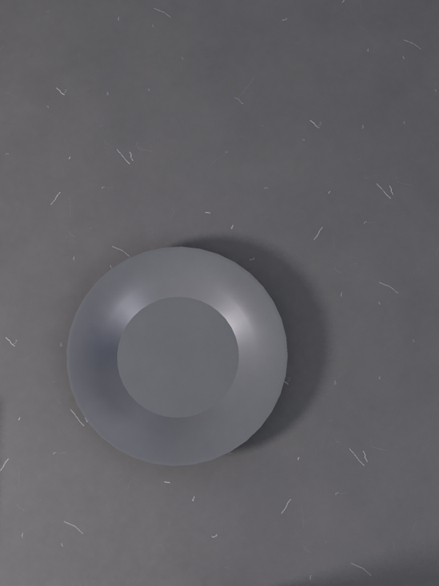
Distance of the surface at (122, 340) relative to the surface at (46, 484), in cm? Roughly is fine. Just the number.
12
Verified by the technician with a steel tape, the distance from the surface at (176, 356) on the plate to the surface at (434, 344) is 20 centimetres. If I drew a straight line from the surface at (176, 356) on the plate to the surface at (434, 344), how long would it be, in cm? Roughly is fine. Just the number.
20
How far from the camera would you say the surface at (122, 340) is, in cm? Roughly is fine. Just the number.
65
